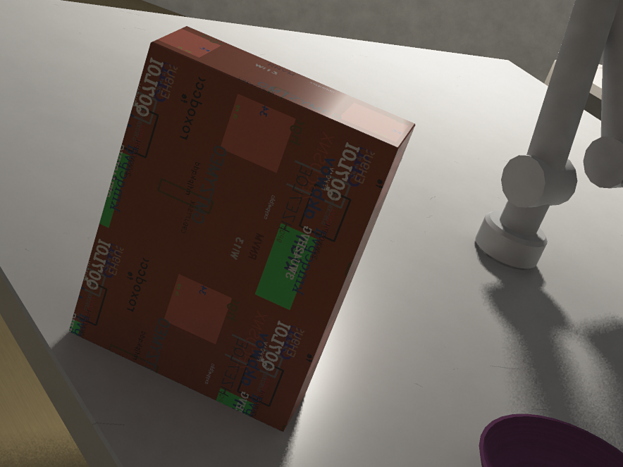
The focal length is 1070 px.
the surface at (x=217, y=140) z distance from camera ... 68 cm
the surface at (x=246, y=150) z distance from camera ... 67.7 cm
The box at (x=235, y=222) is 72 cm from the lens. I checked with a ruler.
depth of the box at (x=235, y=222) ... 72 cm
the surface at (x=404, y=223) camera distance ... 116.9 cm
